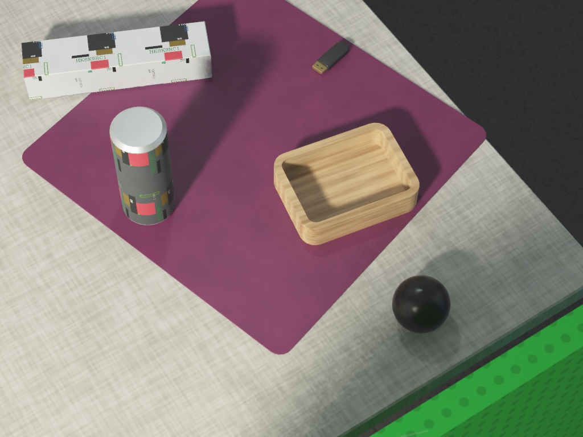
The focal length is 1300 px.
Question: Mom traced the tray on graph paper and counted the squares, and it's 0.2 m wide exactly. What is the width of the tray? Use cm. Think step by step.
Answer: True span ≈ 20.0 cm, as given
So the width is 20.0 cm.
